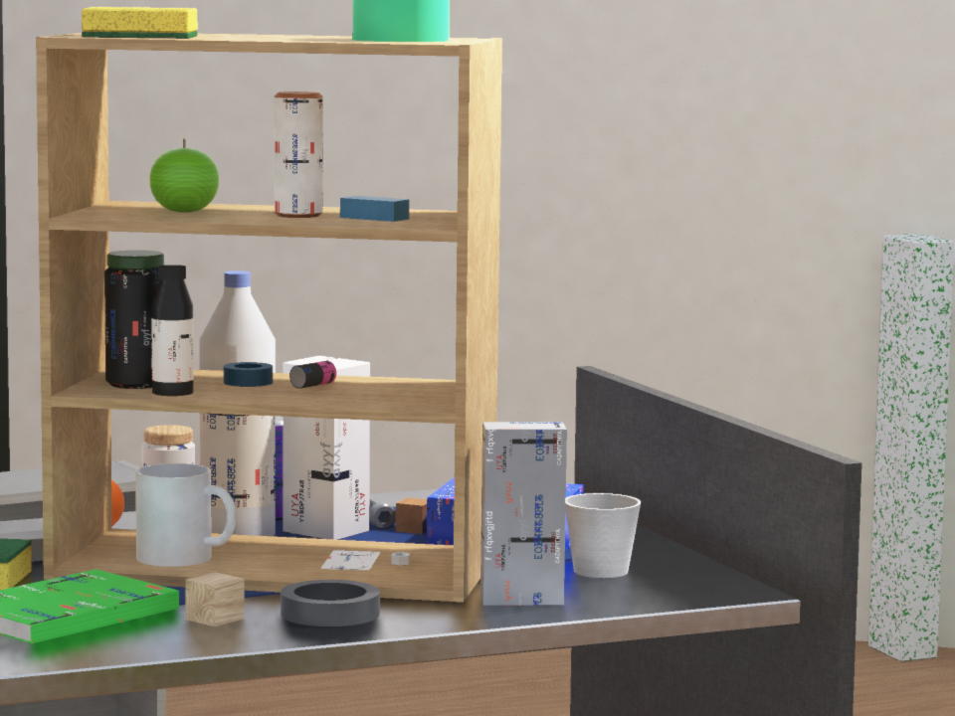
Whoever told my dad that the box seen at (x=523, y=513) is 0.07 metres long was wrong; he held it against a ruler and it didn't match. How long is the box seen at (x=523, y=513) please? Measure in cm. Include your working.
Distance ≈ 273.0 cm
Opposite edges: (522, 605), (524, 421)
Size in pixels = sqrt((524 - 522)^2 + (605 - 421)^2) = 184 px
Focal length ≈ 2580 px
Actual size = distance * size in pixels / focal length = 273.0 * 184 / 2580 = 19.5 cm
